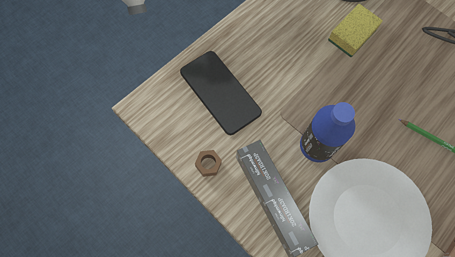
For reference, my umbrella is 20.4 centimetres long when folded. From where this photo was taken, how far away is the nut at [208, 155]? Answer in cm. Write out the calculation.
True size ~ 4.3 cm
Endpoints: (195, 164), (221, 161)
Apparent size = sqrt((221 - 195)**2 + (164 - 161)**2) = 26 px
Focal length ~ 410 px
Depth = focal length * true size / apparent size = 410 * 4.3 / 26 = 67.8 cm
